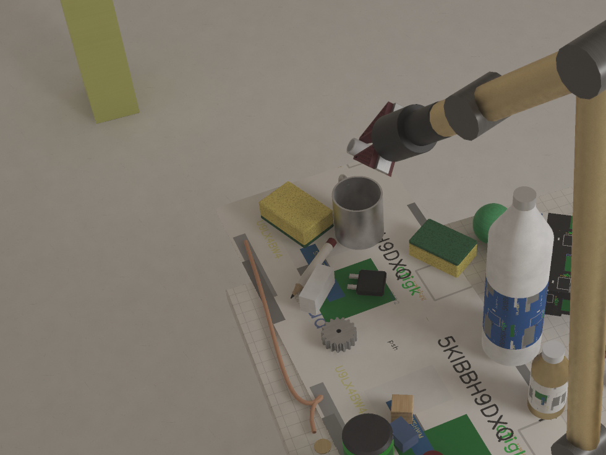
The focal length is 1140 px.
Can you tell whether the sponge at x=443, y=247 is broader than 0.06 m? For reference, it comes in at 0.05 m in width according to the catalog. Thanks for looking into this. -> no
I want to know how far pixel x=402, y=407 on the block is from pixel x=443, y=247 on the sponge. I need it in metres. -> 0.23
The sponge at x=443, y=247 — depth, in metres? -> 1.32
